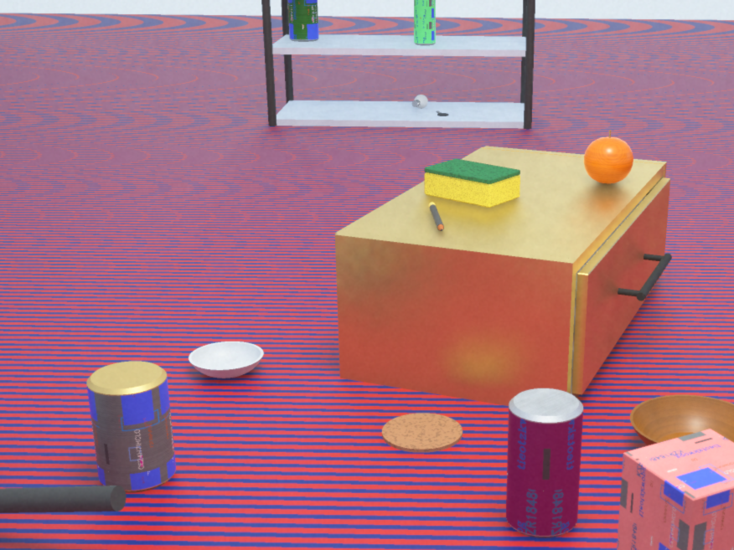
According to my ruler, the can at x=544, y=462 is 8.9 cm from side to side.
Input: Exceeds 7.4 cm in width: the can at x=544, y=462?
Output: yes
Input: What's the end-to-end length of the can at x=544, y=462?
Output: 18.5 cm
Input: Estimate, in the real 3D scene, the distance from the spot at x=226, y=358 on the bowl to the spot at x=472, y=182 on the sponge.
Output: 51.6 cm
